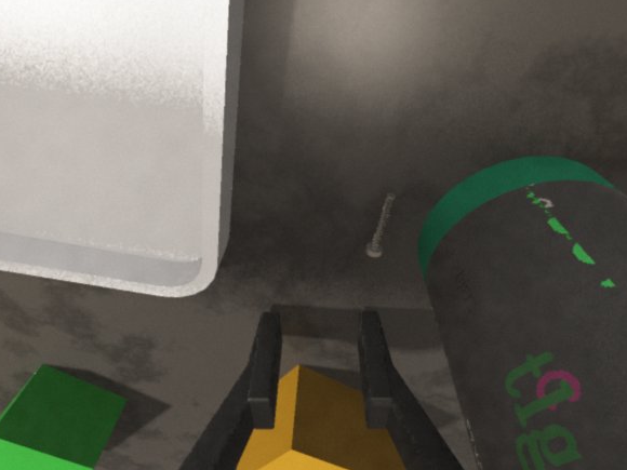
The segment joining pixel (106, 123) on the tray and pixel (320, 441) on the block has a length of 143 mm.
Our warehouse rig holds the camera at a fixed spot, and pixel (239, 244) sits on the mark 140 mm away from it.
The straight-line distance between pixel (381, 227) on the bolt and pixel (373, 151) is 27 mm.
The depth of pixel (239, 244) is 140 mm.
